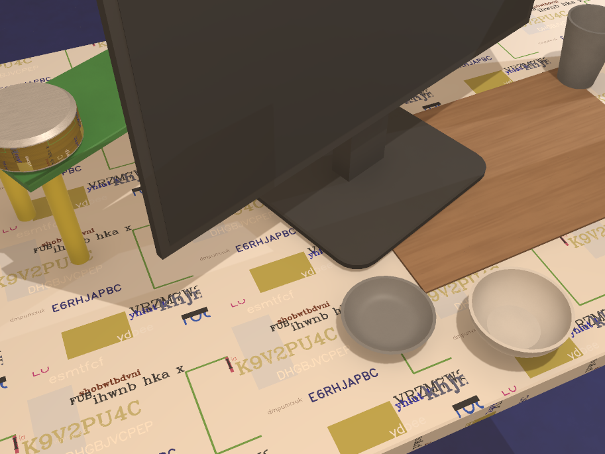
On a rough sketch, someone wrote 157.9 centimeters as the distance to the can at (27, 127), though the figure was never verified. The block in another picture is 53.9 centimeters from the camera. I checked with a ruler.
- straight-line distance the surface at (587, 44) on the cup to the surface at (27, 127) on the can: 61.9 centimeters.
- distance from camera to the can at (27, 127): 57.5 centimeters.
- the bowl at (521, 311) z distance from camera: 63.8 centimeters.
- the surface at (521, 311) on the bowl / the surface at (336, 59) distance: 28.2 centimeters.
